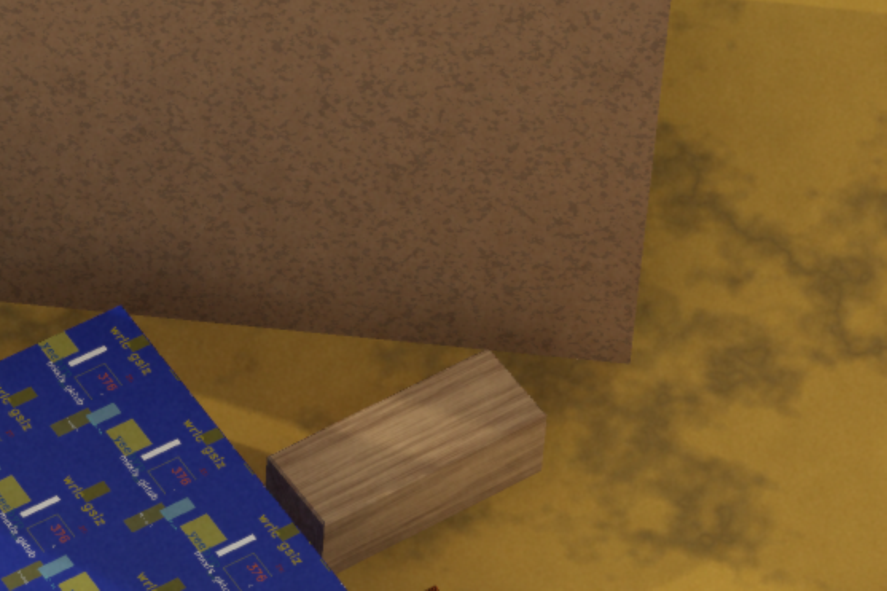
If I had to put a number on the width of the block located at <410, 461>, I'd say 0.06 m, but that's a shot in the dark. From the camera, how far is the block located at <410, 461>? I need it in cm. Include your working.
Physical size ~ 5.0 cm
Edges: (381, 401), (440, 520)
Size in pixels = sqrt((440 - 381)**2 + (520 - 401)**2) = 133 px
Focal length ~ 6370 px
Depth = focal length * physical size / size in pixels = 6370 * 5.0 / 133 = 239.5 cm
